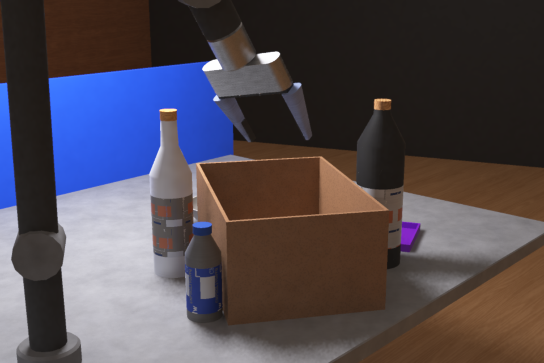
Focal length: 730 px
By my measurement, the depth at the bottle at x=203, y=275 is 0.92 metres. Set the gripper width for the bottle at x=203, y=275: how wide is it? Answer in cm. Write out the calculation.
Distance from the camera: about 92.0 cm (your figure)
Endpoints: (185, 272), (221, 271)
Apparent size = sqrt((221 - 185)^2 + (272 - 271)^2) = 36 px
Real size = distance from the camera * apparent size / focal length = 92.0 * 36 / 730 = 4.5 cm
